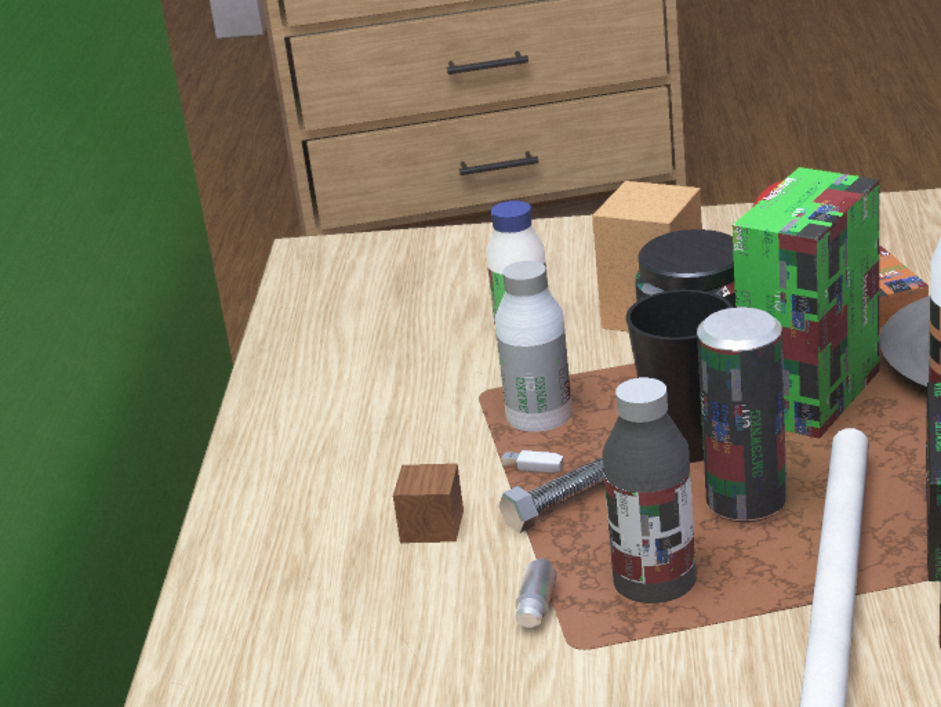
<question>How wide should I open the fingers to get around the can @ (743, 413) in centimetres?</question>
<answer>roughly 5.2 cm</answer>
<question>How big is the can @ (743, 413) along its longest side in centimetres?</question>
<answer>13.9 cm.</answer>
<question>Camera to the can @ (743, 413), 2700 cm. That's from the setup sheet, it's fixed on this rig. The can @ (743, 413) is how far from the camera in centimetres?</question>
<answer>It looks closer to 114.7 cm, so I'd double-check that 2700 cm.</answer>
